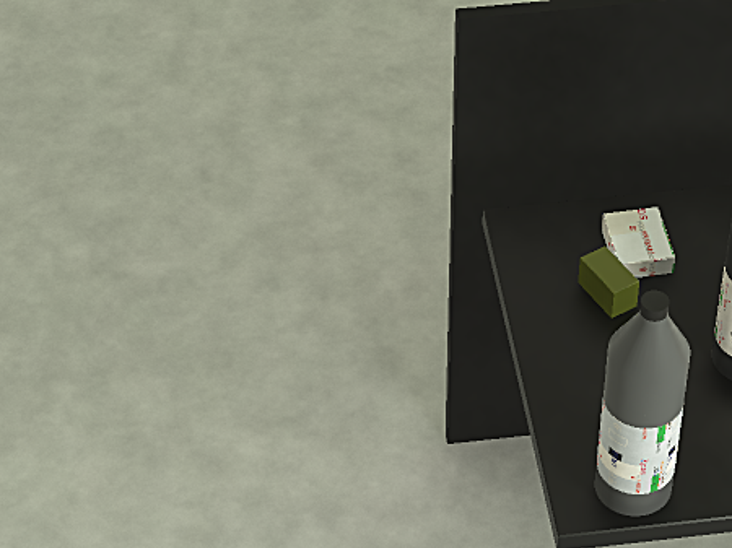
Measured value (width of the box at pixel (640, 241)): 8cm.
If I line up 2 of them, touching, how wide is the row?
16cm
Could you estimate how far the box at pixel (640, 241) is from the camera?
327cm
